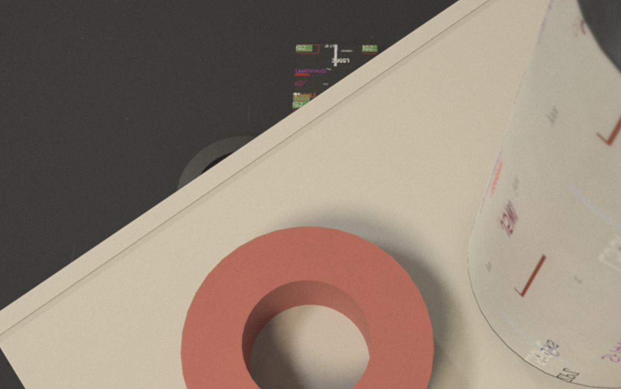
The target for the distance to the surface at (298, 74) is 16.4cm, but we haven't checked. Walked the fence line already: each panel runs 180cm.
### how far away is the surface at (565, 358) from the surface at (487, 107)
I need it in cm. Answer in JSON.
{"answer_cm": 8.7}

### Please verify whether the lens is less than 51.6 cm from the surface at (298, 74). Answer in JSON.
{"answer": false}

